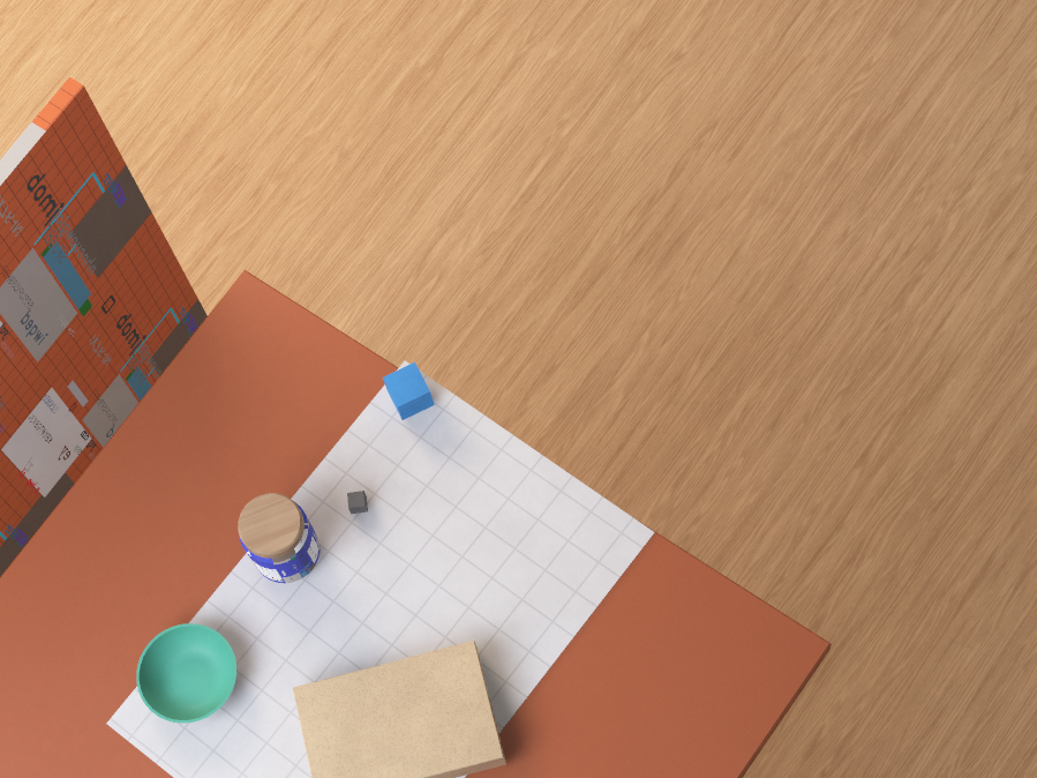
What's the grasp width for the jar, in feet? Approximately 0.2 feet.
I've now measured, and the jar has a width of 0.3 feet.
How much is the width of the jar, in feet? 0.3 feet.
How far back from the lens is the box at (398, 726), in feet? Approximately 8.6 feet.
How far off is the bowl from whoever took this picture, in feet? Approximately 8.9 feet.
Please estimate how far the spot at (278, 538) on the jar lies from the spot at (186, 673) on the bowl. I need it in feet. Approximately 0.8 feet.
